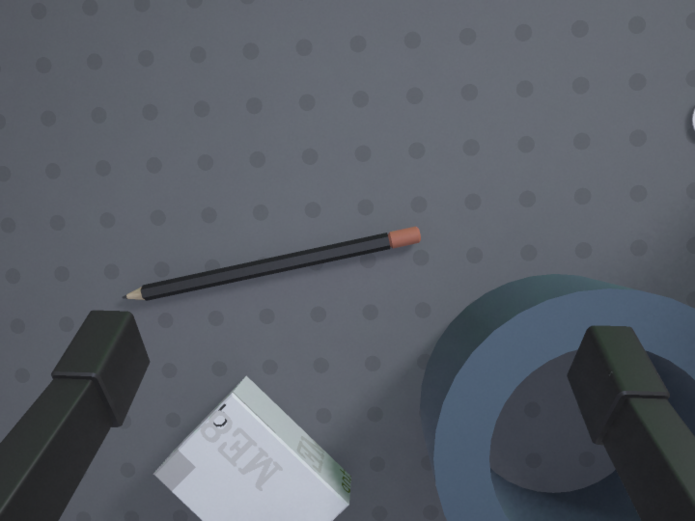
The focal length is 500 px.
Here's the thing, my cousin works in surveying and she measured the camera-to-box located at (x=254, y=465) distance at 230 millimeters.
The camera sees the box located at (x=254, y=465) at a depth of 230 millimeters.
